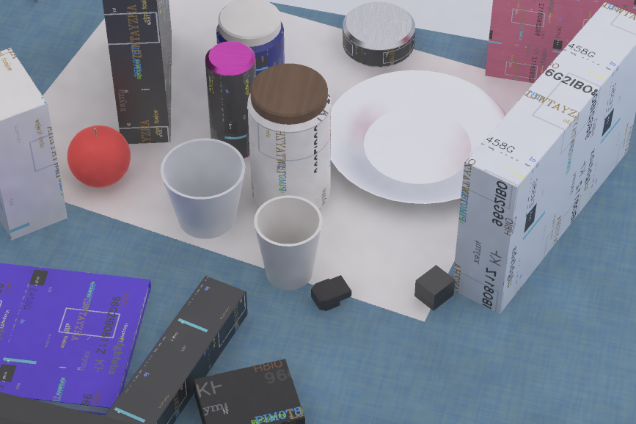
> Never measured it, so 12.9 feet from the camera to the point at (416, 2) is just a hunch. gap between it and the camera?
Approximately 9.5 feet
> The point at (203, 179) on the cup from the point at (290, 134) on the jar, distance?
Approximately 0.5 feet
